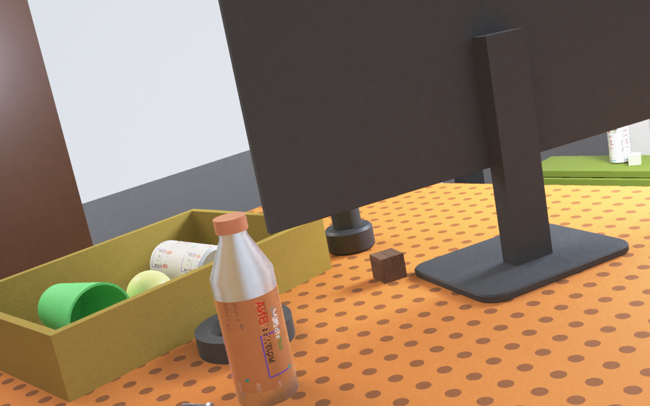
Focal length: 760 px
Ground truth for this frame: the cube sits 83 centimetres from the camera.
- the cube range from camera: 83 centimetres
